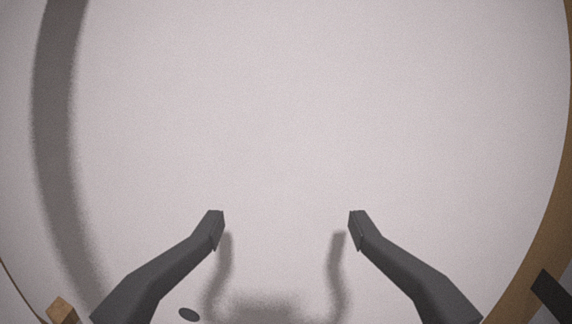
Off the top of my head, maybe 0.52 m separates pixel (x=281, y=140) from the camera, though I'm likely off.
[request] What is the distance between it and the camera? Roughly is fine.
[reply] approximately 0.14 m
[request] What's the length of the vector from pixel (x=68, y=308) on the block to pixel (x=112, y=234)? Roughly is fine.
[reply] approximately 0.28 m
